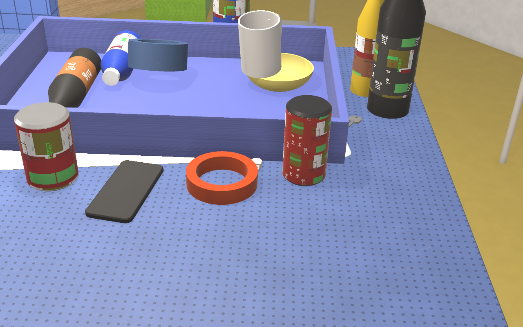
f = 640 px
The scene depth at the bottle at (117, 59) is 118.6 cm.
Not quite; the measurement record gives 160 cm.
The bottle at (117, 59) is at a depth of 160 cm.
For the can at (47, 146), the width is 9.7 cm.
